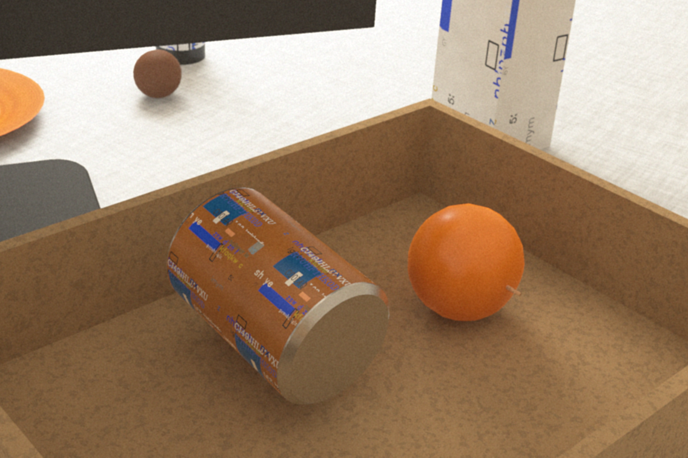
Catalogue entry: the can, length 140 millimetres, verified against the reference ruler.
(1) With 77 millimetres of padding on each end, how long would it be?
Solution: 294 millimetres
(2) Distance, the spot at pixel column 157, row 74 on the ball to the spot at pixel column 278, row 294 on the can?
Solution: 465 millimetres
